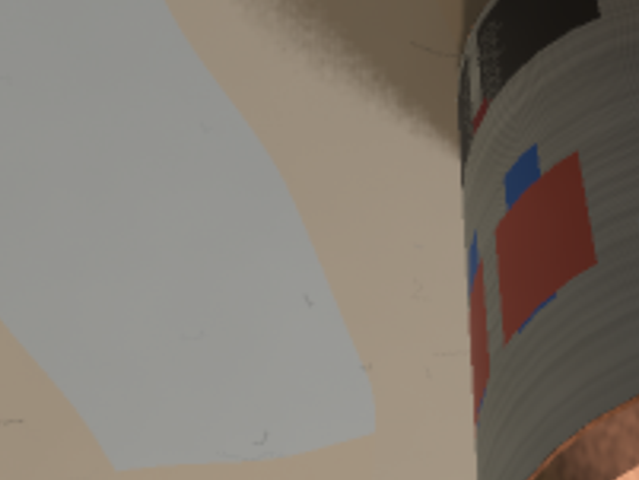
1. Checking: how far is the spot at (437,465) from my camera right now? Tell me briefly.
Approximately 32.7 centimeters.
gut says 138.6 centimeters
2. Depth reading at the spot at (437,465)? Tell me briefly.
I'd estimate 32.7 centimeters.
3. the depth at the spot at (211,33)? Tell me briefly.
27.3 centimeters or so.
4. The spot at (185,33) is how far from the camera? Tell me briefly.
Its depth is about 27.3 centimeters.
